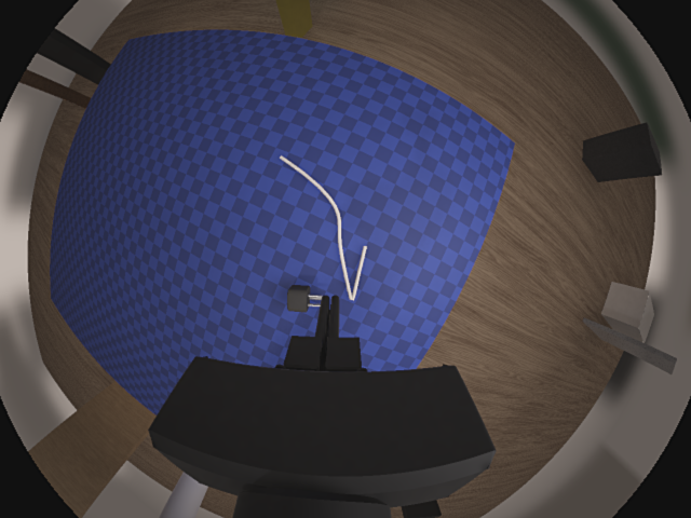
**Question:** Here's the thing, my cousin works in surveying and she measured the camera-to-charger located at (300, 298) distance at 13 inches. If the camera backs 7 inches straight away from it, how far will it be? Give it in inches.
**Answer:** 20 inches.

